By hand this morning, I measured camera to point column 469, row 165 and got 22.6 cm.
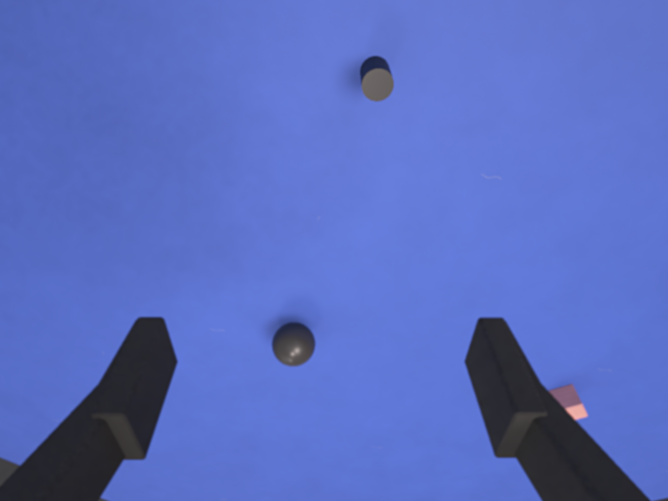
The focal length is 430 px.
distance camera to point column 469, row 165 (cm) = 22.6
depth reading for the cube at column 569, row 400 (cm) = 33.7
